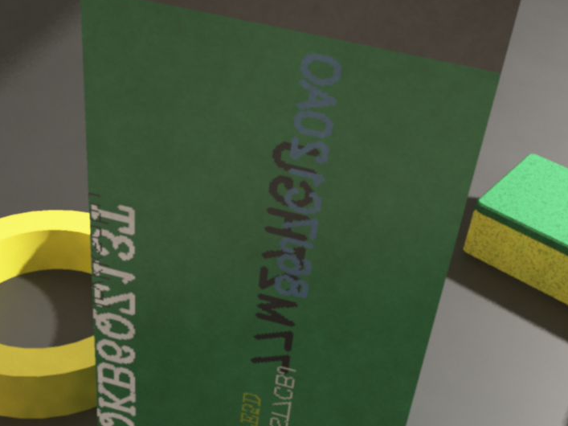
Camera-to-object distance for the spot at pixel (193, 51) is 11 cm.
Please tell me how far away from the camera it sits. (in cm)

11

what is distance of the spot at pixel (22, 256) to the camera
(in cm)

40.1

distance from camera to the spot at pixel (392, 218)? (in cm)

11.7

